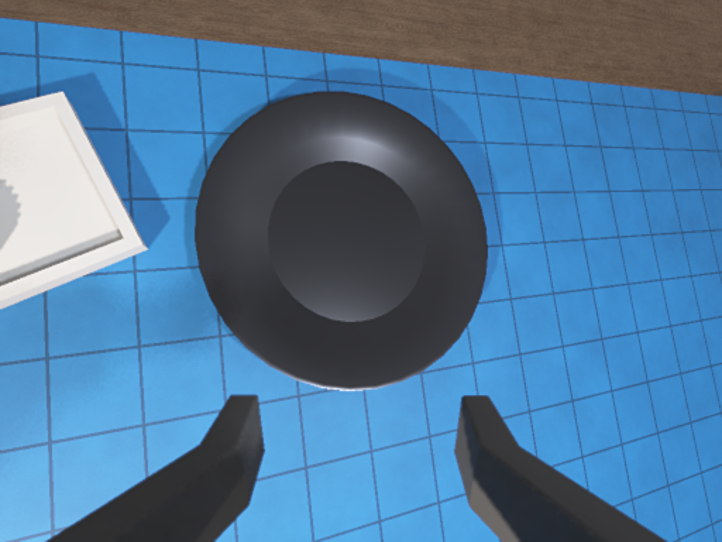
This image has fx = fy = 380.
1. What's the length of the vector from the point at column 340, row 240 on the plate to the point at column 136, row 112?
17.4 cm
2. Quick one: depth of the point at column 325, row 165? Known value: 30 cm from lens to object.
30 cm
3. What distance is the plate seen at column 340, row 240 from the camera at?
29.5 cm
